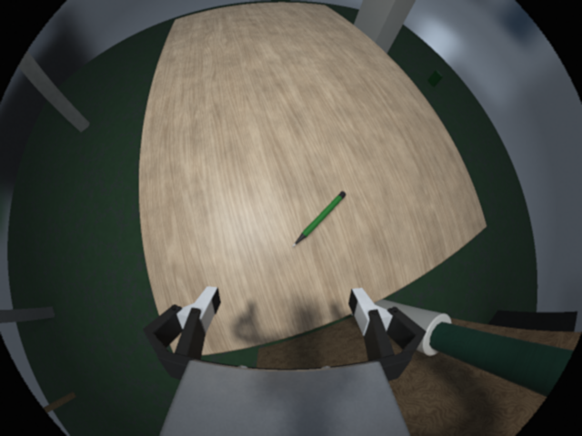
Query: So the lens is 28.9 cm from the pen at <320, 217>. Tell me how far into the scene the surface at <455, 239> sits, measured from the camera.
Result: ~32.5 cm
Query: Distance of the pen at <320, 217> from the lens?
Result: 28.9 cm
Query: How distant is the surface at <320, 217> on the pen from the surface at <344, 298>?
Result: ~13.1 cm
